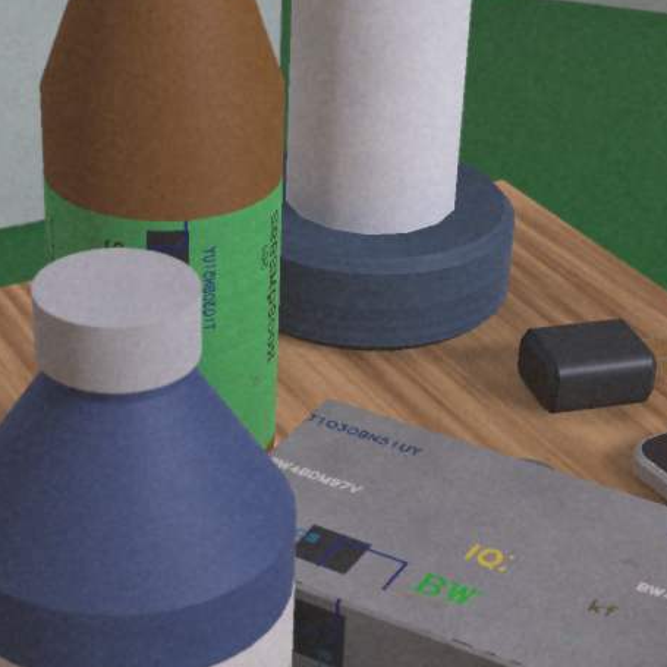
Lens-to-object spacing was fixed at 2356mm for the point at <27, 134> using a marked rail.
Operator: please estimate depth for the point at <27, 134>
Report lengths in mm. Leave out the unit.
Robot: 2356
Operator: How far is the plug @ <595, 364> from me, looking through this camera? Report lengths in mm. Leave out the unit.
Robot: 584
